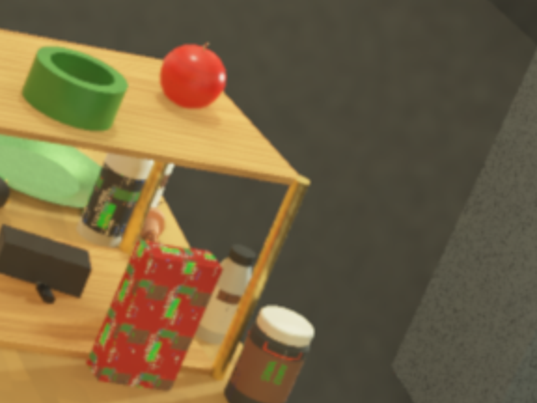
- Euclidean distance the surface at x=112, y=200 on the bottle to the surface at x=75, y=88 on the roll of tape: 0.44 meters
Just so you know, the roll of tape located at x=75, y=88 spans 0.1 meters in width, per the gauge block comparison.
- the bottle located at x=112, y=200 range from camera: 3.62 meters
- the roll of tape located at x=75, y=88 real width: 0.1 meters
